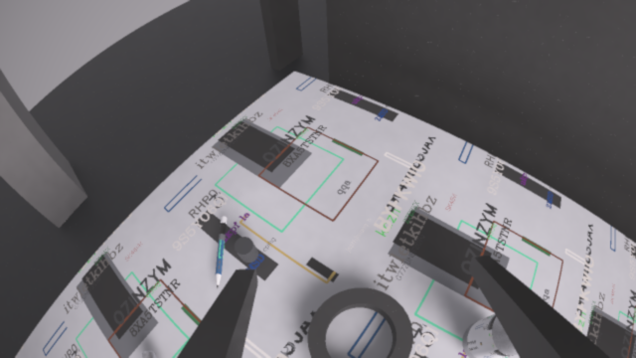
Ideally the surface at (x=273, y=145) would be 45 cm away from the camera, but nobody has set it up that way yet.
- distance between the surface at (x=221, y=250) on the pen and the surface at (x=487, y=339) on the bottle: 33 cm
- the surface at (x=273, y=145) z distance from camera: 47 cm
